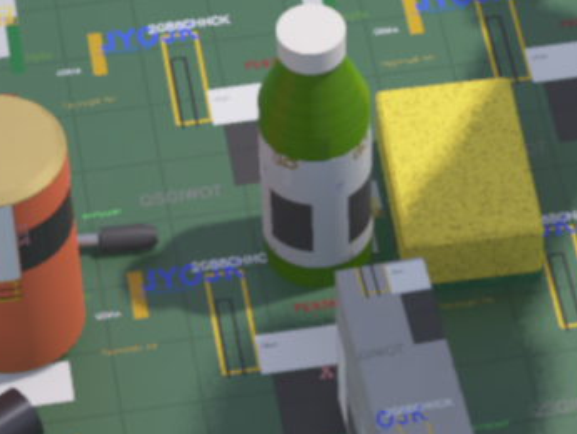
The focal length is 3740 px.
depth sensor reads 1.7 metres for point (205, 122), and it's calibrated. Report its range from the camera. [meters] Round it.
I'll go with the given 1.7 metres.
